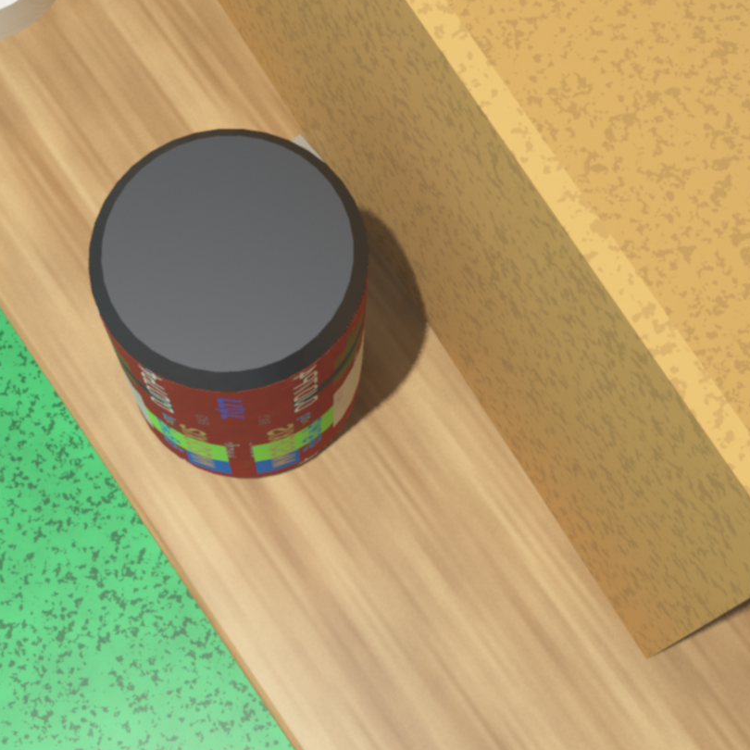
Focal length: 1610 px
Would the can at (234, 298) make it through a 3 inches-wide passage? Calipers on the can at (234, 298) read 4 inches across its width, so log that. No.
